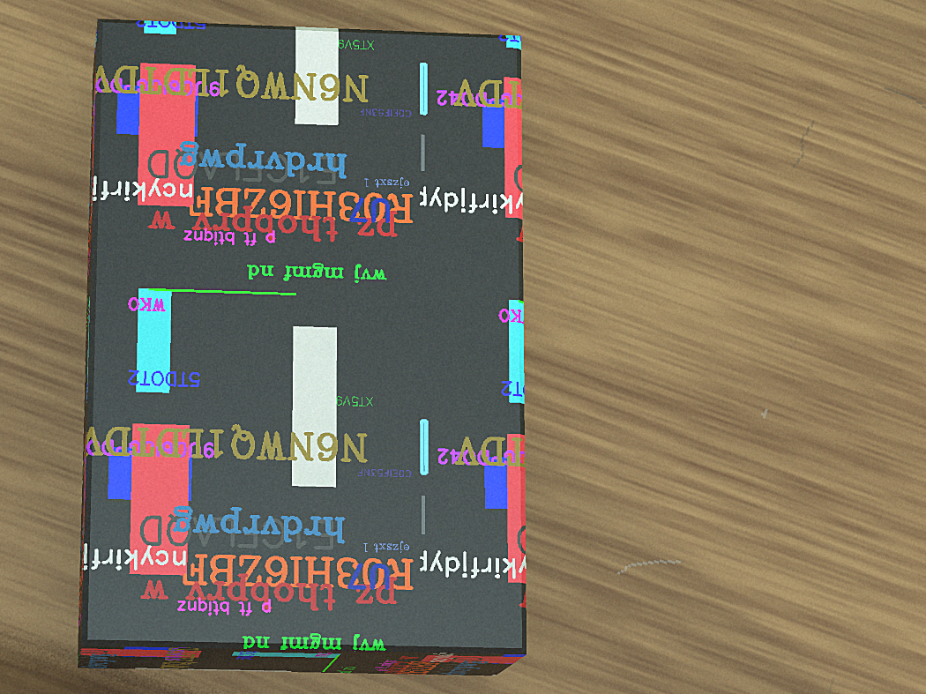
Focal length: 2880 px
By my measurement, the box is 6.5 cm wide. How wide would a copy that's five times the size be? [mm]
325 millimeters.
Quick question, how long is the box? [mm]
97 millimeters.
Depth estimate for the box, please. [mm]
425 millimeters.
